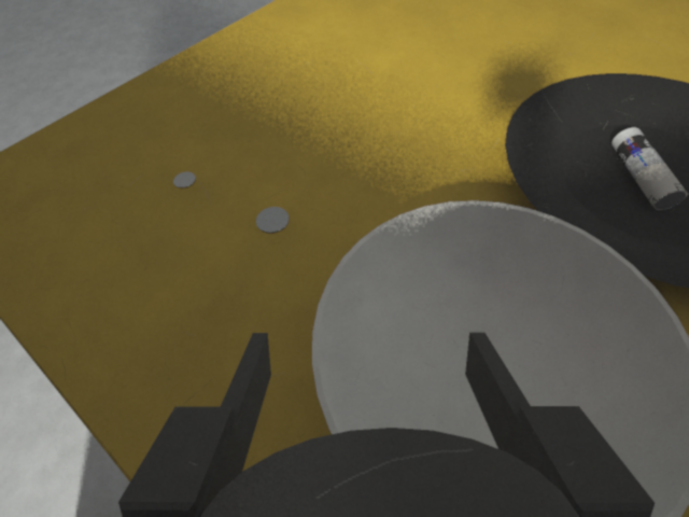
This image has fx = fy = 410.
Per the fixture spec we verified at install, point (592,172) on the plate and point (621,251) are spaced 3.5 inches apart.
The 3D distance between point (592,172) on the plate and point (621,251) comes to 3.5 inches.
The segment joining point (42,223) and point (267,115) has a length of 8.4 inches.
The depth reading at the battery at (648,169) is 12.1 inches.
